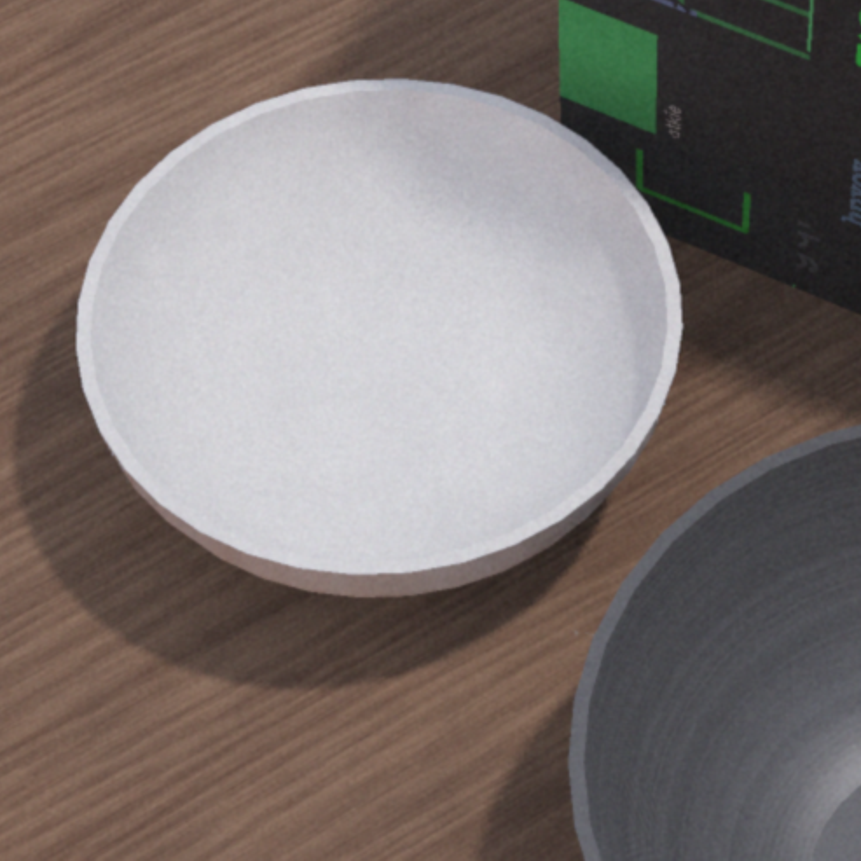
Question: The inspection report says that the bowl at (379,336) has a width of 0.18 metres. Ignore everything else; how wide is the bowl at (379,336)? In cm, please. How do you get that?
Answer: Real size ≈ 18.0 cm (as stated)
No estimate is needed, so the answer is 18.0 cm.
